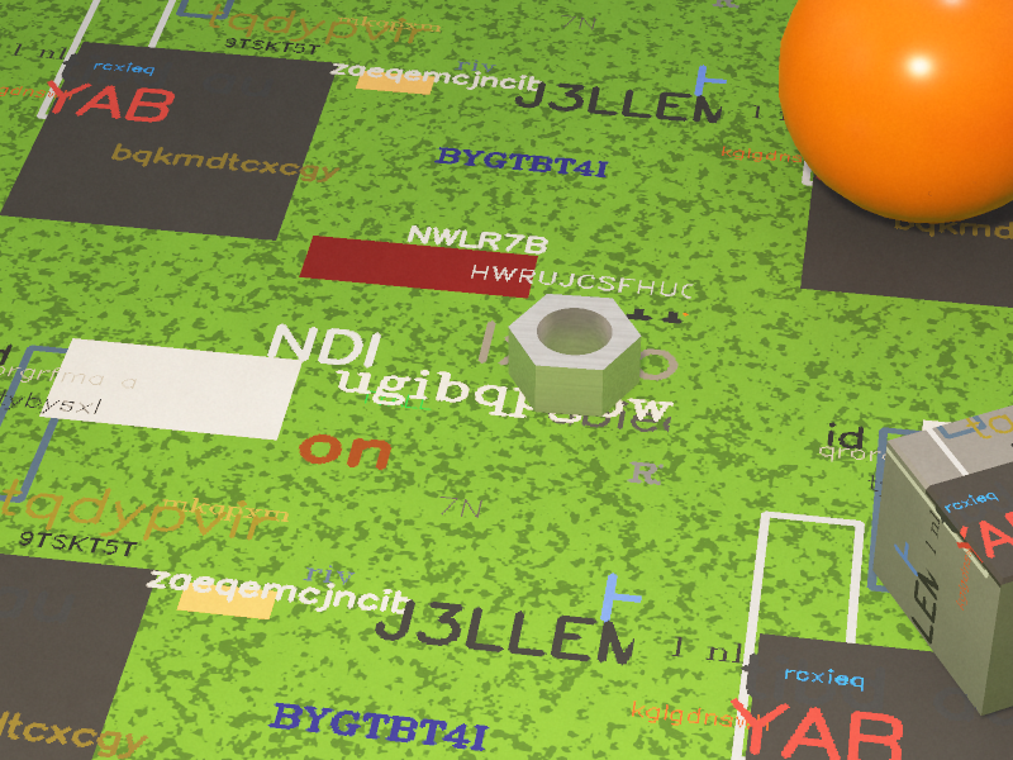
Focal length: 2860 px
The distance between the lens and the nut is 24.7 in.
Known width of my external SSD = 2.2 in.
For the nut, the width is 1.2 in.
